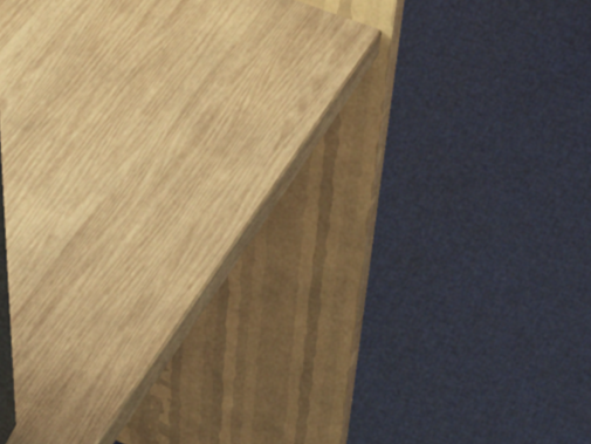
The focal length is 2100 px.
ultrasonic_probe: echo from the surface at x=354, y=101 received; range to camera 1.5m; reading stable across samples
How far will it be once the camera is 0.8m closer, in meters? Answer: 0.7m
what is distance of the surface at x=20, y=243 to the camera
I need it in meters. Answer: 1.29m
